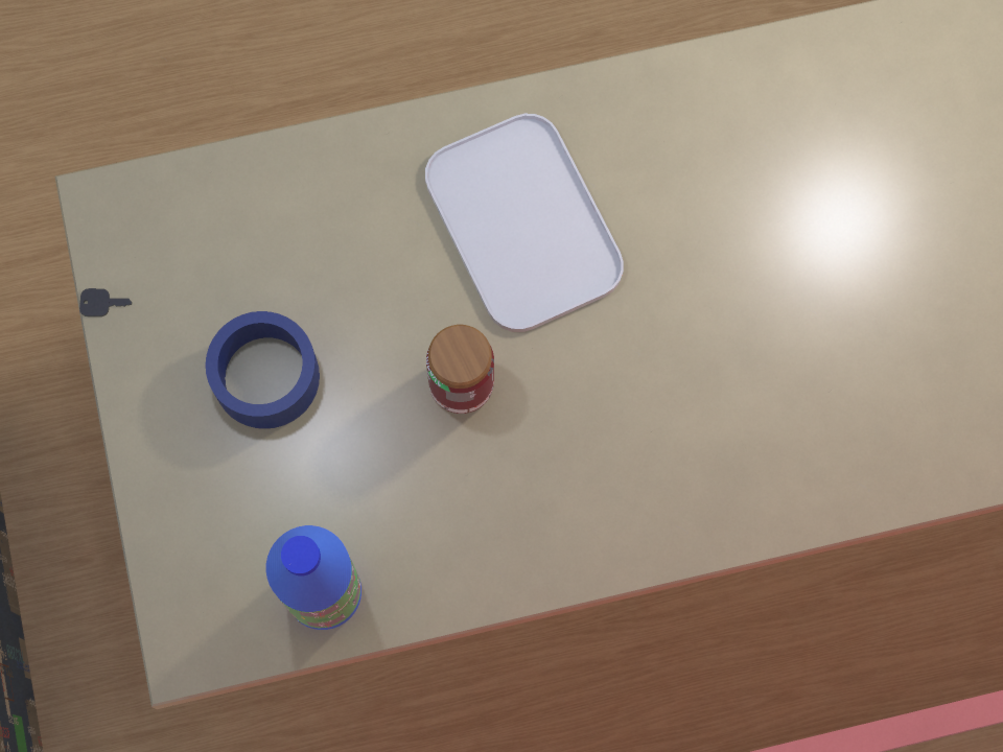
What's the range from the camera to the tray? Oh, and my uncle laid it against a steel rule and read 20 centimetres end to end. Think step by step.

True size ≈ 20.0 cm, as given
Edge pixels: (480, 131), (568, 312)
Size in the image = √((568 − 480)² + (312 − 131)²) = 201 px
Focal length ≈ 1750 px
Distance = focal length × true size / size in the image = 1750 × 20.0 / 201 = 174.1 cm
